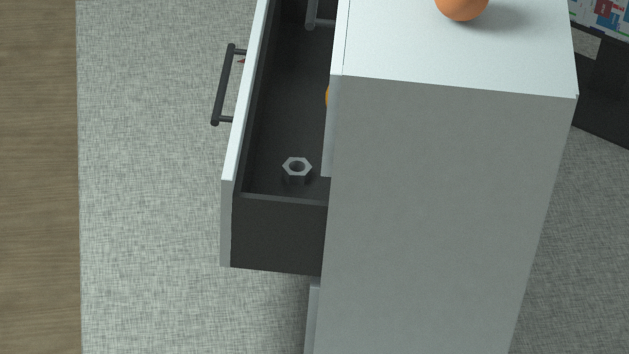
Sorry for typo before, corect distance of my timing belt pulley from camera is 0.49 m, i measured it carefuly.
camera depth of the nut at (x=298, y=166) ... 1.49 m
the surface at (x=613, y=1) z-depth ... 1.8 m
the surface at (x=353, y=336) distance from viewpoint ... 1.4 m
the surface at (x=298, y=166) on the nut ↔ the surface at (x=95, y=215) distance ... 0.33 m
